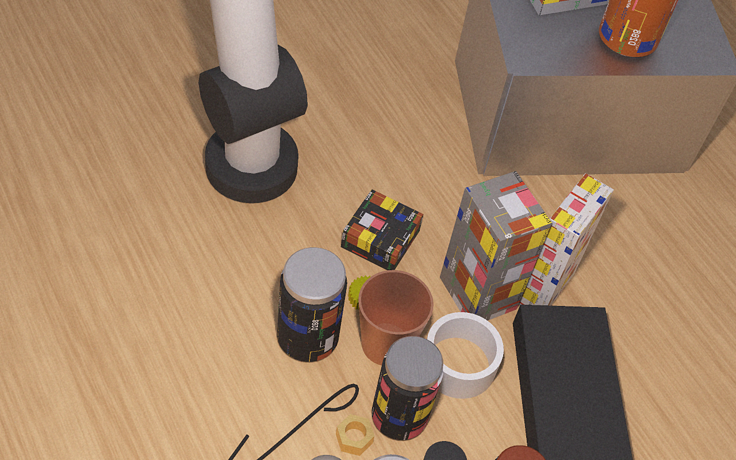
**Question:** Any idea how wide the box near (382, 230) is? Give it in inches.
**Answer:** 3.2 inches.

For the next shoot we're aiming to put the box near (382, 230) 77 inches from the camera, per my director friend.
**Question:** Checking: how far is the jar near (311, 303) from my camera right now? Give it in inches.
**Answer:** 45.8 inches.

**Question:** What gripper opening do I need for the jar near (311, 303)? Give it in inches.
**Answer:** 2.9 inches.

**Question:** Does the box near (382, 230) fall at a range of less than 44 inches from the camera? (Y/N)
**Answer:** N.

